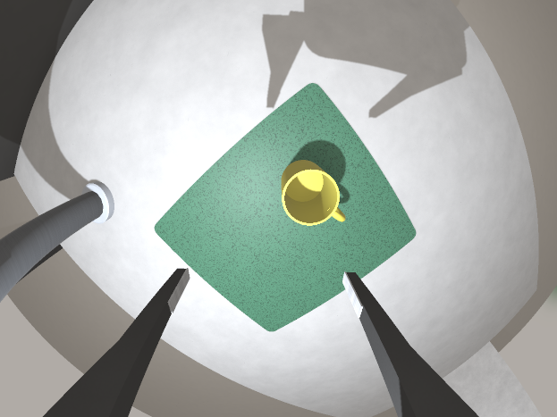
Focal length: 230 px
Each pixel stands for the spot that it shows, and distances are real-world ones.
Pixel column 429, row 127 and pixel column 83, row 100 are 27.6 inches apart.
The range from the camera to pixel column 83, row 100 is 12.7 inches.
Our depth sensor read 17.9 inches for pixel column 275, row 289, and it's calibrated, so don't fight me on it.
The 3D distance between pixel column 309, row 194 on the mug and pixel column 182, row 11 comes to 16.3 inches.
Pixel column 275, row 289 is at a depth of 17.9 inches.
